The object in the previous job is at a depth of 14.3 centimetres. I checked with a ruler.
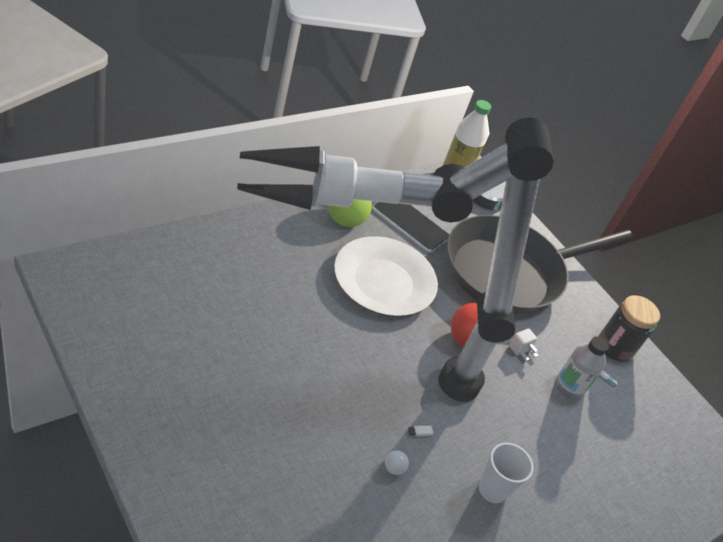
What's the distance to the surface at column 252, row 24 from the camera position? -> 325.8 centimetres
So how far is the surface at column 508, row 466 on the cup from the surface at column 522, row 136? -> 51.8 centimetres
